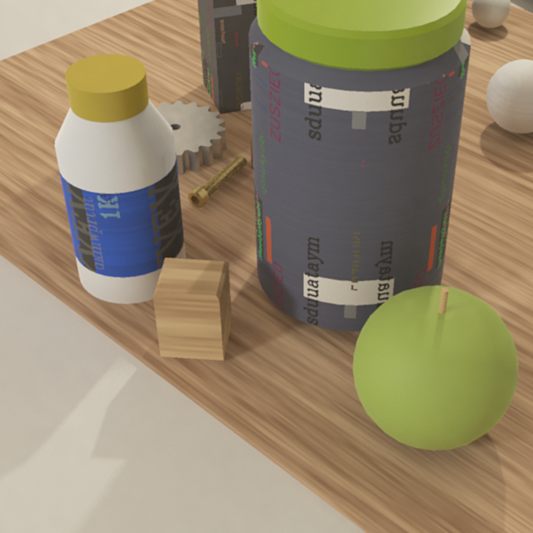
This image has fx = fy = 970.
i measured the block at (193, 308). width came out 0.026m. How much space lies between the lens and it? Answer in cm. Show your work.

Physical size ~ 2.6 cm (your figure)
Edge pixels: (154, 306), (231, 311)
Size in the image = sqrt((231 - 154)**2 + (311 - 306)**2) = 77 px
Depth = focal length * physical size / size in the image = 970 * 2.6 / 77 = 32.8 cm
